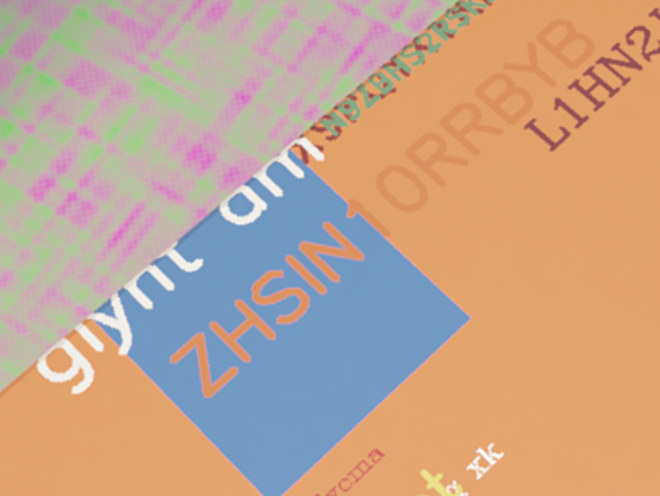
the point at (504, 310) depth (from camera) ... 5 inches
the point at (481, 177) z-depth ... 5.2 inches
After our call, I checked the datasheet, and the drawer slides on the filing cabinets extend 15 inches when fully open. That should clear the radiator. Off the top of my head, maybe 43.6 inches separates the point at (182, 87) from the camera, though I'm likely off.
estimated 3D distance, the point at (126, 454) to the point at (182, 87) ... 10.3 inches
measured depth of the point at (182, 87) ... 14.9 inches
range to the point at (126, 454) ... 4.8 inches
